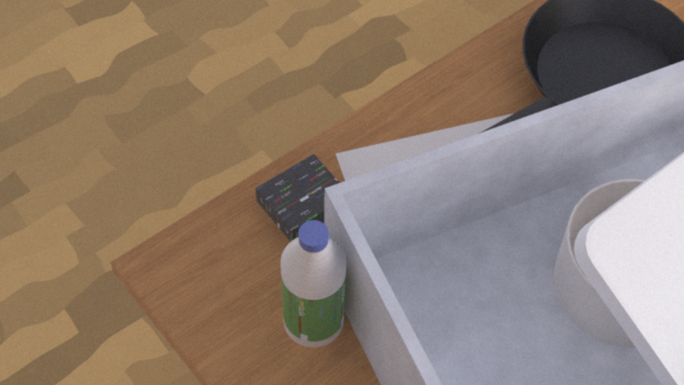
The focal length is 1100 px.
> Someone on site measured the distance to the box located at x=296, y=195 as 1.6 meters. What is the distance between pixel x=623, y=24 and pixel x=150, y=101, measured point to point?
Measured in 3D, the distance from pixel x=623, y=24 to pixel x=150, y=101 is 1.26 meters.
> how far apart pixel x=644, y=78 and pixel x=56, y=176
A straight line from pixel x=644, y=78 to pixel x=56, y=176 would be 1.5 meters long.
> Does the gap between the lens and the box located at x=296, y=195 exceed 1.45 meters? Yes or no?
Yes
